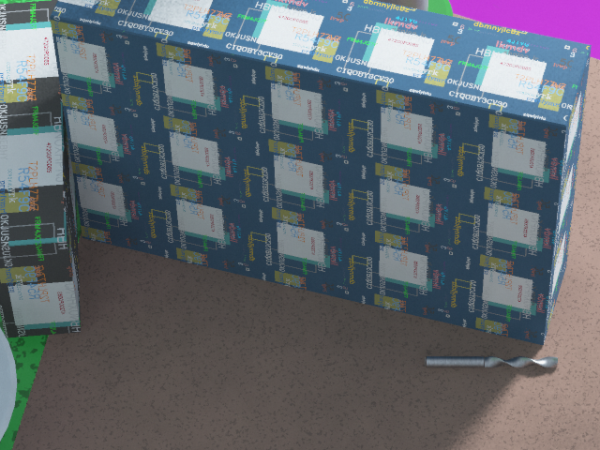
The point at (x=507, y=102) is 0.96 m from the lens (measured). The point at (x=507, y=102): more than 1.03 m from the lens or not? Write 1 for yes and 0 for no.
0
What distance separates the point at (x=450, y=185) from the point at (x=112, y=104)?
The point at (x=450, y=185) and the point at (x=112, y=104) are 0.15 m apart.
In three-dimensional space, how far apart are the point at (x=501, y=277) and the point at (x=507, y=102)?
The distance from the point at (x=501, y=277) to the point at (x=507, y=102) is 0.11 m.
